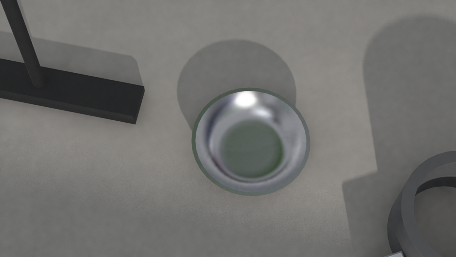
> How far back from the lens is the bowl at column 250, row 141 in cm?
64 cm.
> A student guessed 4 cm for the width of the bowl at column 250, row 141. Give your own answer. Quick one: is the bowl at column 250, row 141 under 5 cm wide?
No.
